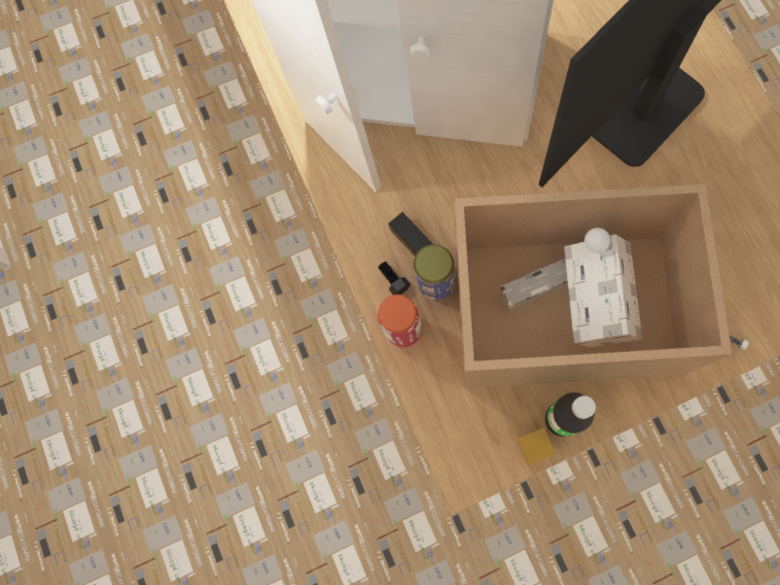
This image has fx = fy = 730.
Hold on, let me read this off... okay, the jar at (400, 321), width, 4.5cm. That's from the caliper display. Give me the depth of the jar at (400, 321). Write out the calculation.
Physical span = 4.5 cm, as given
Edge pixels: (382, 329), (417, 312)
Span in the image = sqrt((417 - 382)^2 + (329 - 312)^2) = 39 px
Depth = focal length * physical span / span in the image = 730 * 4.5 / 39 = 84.2 cm
